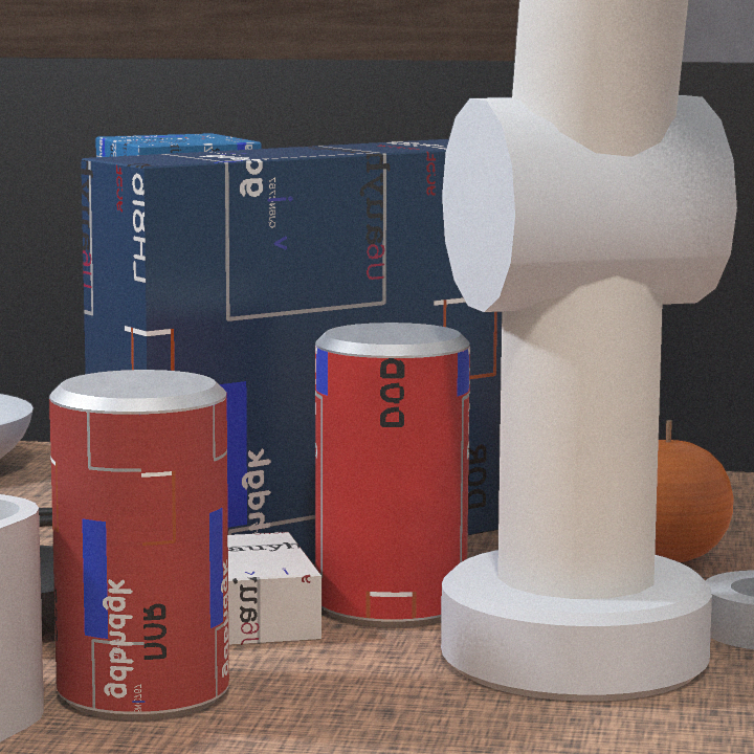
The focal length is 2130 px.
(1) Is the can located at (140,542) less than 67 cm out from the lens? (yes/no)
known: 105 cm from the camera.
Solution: No
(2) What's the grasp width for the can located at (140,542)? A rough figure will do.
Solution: 9 cm wide.
